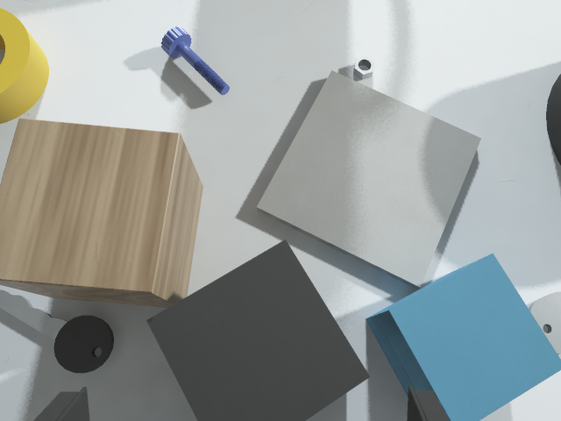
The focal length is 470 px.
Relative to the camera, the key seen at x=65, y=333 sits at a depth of 19.6 centimetres.
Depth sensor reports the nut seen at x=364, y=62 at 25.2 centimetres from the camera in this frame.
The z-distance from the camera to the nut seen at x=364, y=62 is 25.2 centimetres.
